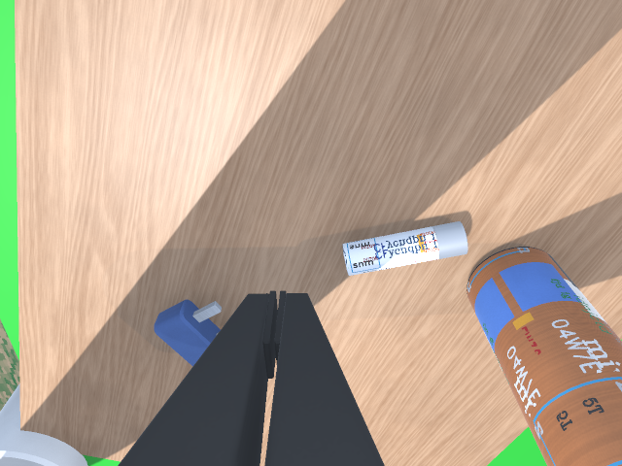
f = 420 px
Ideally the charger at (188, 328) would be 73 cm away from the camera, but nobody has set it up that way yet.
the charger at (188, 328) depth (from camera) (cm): 25.2
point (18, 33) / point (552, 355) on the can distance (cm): 26.8
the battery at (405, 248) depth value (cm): 22.4
